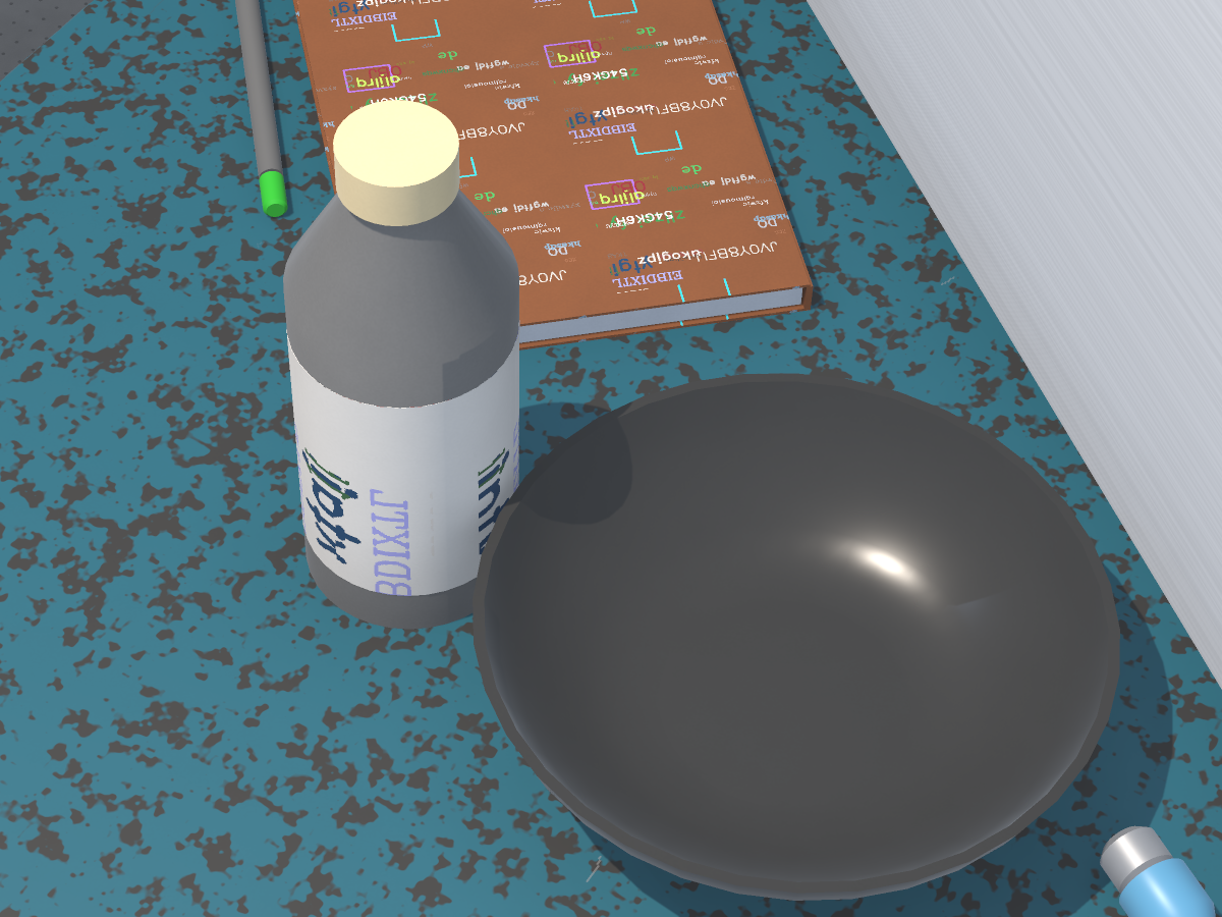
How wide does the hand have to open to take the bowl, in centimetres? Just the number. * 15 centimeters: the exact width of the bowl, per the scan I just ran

15

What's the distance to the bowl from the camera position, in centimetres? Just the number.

71.1

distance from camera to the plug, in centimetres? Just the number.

65.3

